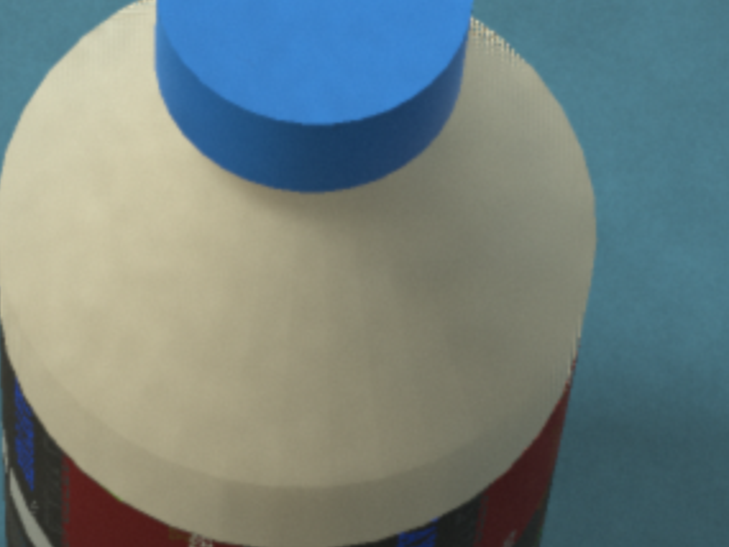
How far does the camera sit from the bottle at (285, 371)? That's 471 millimeters.
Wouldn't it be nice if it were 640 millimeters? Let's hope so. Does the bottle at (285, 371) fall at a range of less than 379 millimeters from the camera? nope
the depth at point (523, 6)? Roughly 627 millimeters.
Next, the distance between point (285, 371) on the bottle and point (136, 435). It's about 18 millimeters.
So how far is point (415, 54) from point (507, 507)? It's about 73 millimeters.
